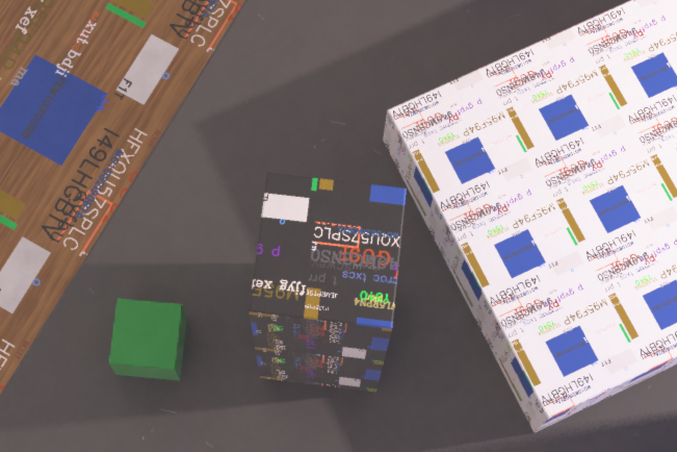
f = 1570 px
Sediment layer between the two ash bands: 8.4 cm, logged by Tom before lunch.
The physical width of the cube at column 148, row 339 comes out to 4 cm.
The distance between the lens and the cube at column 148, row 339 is 88.5 cm.
